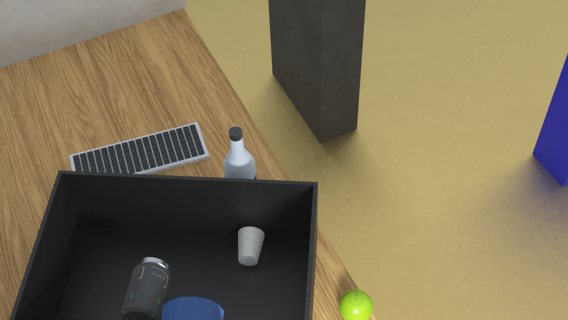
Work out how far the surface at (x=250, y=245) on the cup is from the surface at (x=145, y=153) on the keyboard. 0.44 meters
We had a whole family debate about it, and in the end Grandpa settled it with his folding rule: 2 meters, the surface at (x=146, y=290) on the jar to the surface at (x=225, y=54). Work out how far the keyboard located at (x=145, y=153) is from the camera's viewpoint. 2.13 meters
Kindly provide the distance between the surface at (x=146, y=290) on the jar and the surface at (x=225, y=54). 2 meters
